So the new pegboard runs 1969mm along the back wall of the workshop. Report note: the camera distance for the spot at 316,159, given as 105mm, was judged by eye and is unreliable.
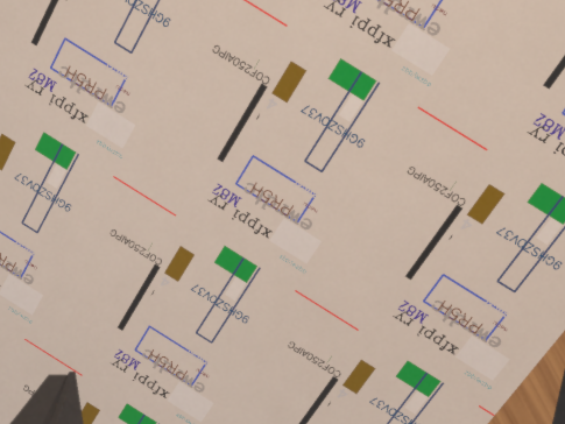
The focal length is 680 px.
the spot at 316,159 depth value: 210mm
